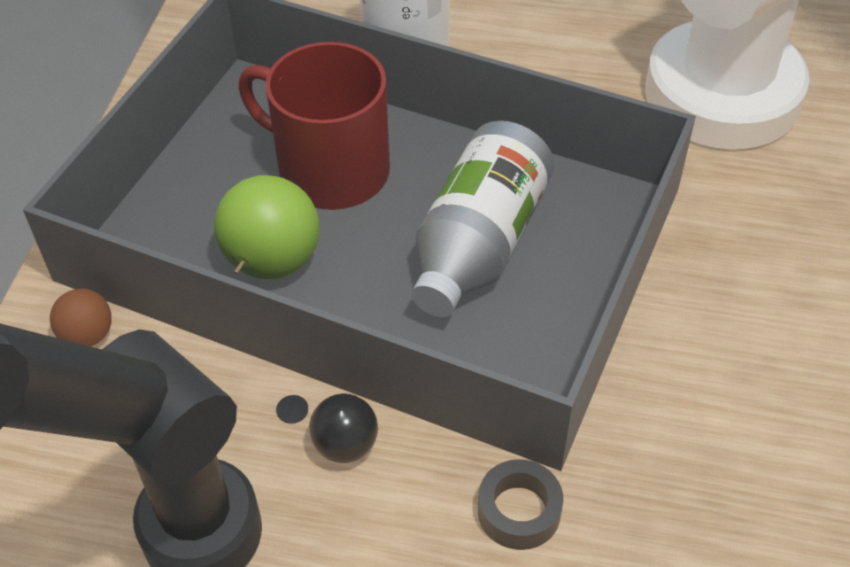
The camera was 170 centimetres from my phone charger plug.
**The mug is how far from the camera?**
79.7 centimetres

